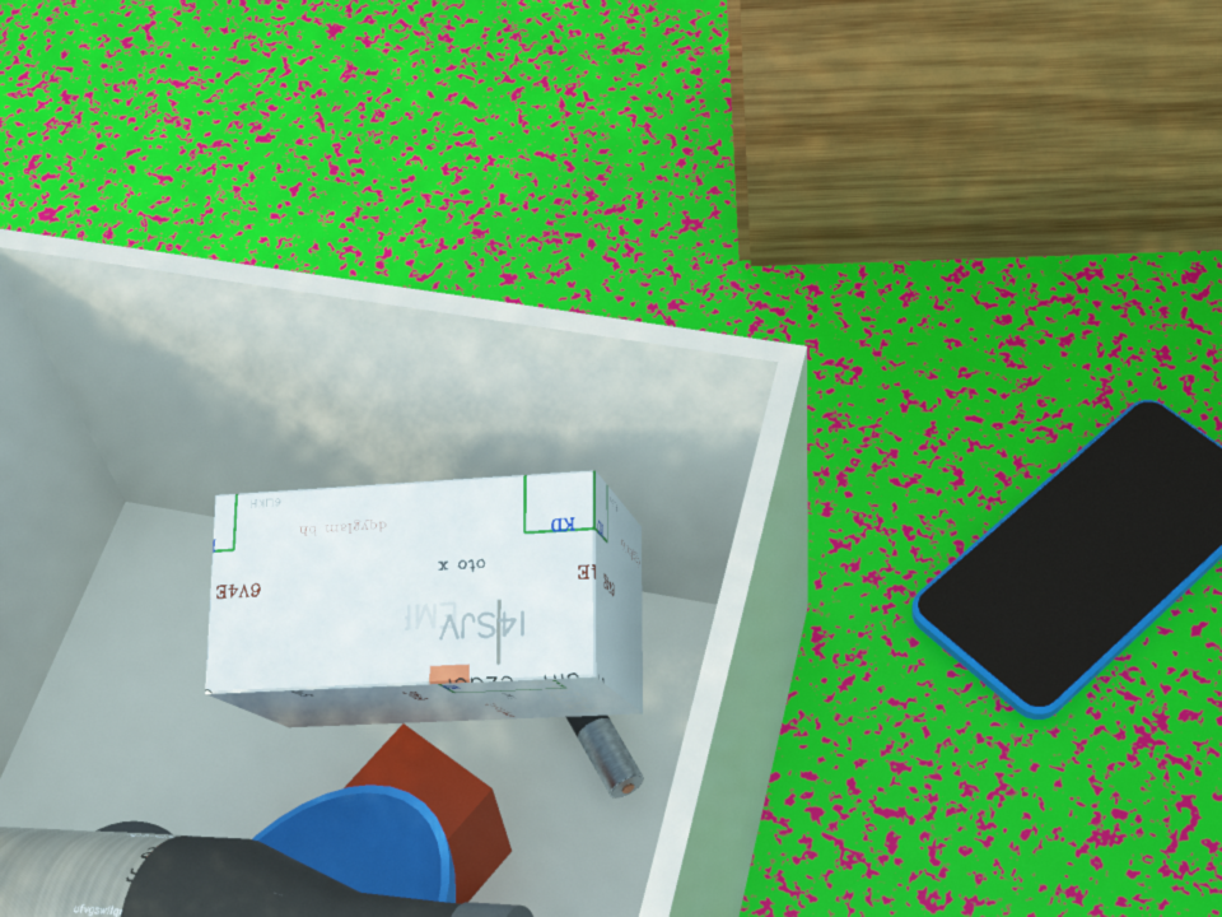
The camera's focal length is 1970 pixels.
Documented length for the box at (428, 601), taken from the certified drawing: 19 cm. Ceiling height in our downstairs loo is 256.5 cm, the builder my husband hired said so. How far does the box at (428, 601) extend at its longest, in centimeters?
19 cm
